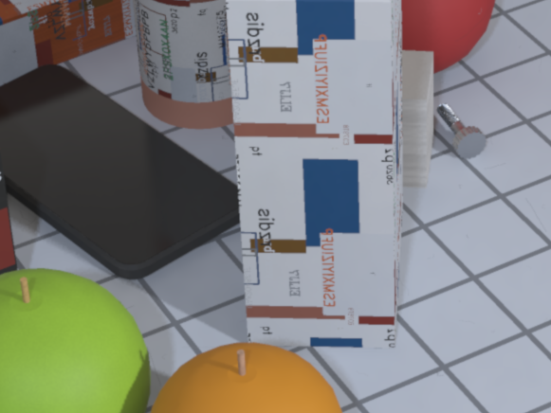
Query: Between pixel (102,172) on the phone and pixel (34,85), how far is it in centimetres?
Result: 7.6
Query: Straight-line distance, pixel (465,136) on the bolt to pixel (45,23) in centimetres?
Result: 20.7
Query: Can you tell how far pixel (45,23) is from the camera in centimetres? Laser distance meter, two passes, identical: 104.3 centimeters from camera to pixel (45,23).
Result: 104.3
